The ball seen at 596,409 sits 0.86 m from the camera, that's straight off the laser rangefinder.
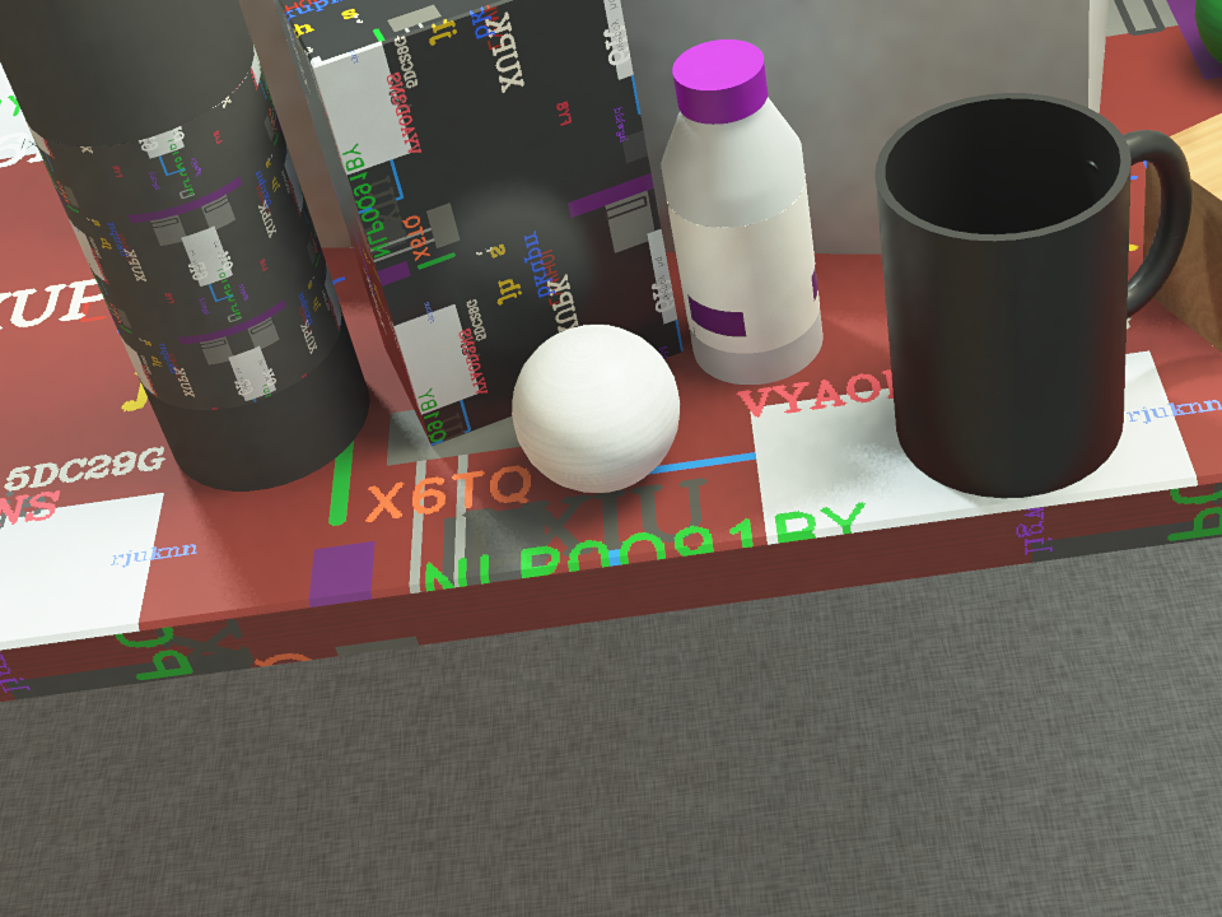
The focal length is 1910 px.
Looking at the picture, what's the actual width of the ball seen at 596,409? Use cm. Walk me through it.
Depth = 86.0 cm (from the question)
Endpoints: (512, 408), (679, 408)
Span in pixels = 679 − 512 = 167 px
Actual span = depth × span in pixels / focal length = 86.0 × 167 / 1910 = 7.5 cm
